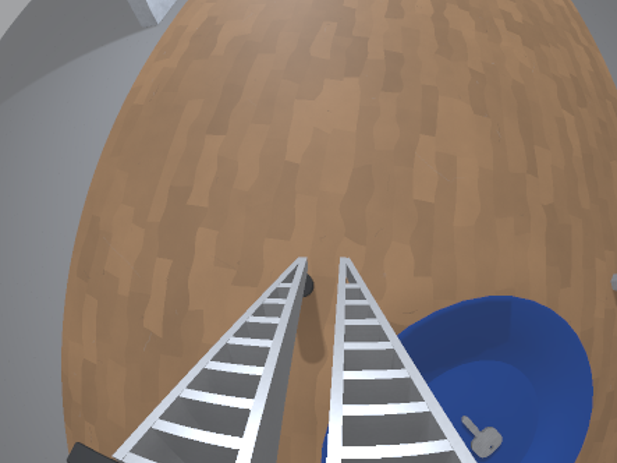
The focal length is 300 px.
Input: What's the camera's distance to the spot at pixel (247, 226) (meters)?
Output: 0.216
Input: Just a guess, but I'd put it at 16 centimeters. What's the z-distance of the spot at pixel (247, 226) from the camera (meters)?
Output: 0.216
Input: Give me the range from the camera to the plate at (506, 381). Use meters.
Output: 0.171
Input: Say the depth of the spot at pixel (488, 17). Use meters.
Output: 0.26
